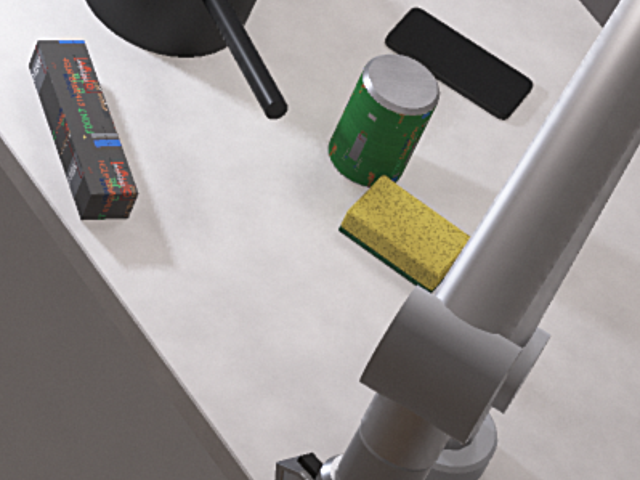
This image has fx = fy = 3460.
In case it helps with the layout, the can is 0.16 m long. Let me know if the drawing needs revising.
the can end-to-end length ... 0.16 m
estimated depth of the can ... 3.95 m
